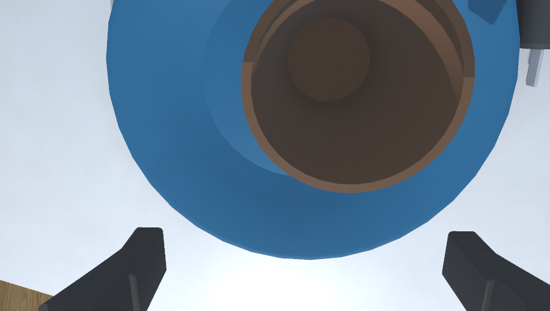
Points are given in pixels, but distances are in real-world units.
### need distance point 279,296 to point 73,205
5.6 inches

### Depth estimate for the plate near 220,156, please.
8.3 inches

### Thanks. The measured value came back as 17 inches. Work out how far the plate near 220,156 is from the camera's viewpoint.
17 inches

